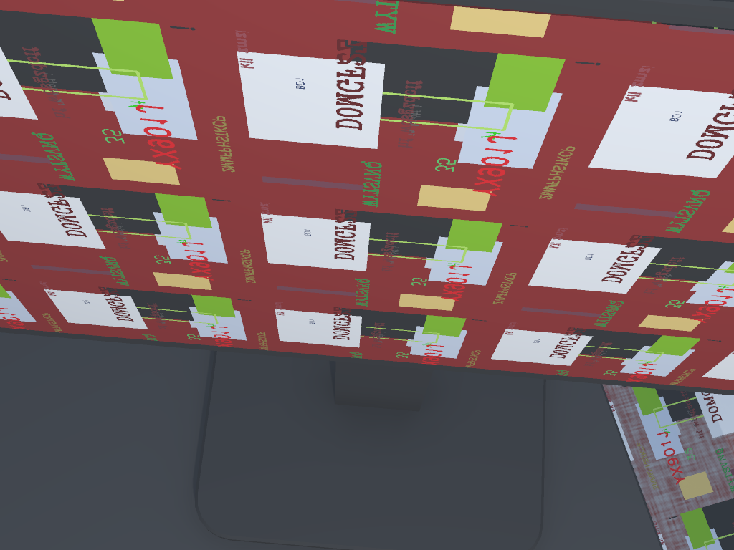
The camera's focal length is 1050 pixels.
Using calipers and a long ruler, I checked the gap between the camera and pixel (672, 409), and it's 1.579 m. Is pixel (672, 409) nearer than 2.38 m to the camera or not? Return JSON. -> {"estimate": true}
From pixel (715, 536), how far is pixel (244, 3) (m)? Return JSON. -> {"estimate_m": 1.432}
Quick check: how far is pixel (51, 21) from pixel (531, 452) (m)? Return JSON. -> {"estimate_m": 0.477}
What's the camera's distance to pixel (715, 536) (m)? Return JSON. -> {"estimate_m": 1.513}
